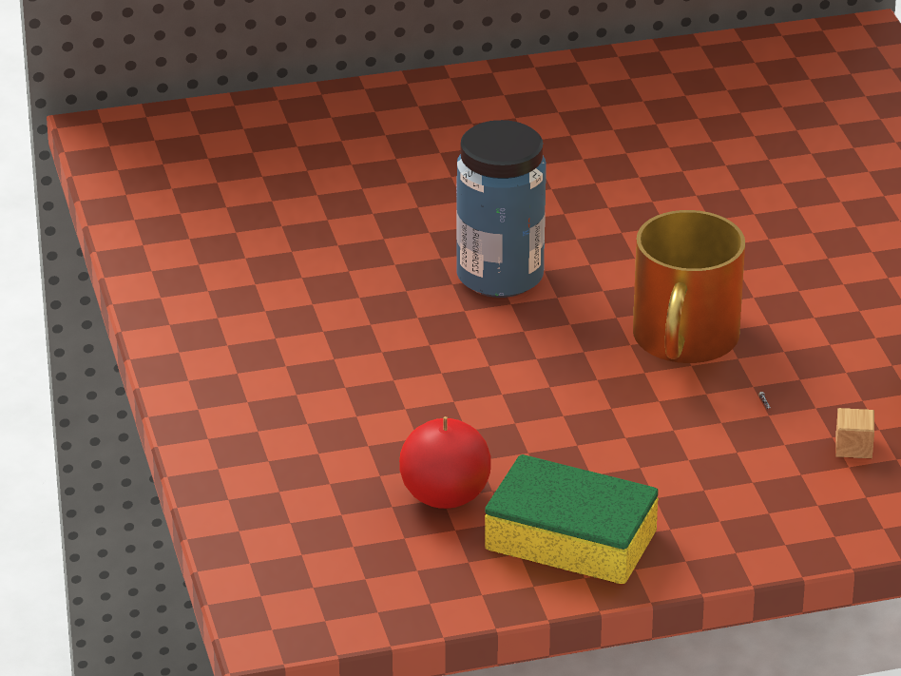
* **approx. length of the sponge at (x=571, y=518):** 0.1 m
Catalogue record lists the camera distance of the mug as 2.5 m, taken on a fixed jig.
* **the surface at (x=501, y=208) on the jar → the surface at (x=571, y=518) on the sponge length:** 0.3 m
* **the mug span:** 0.1 m
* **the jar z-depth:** 2.5 m
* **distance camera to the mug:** 2.5 m
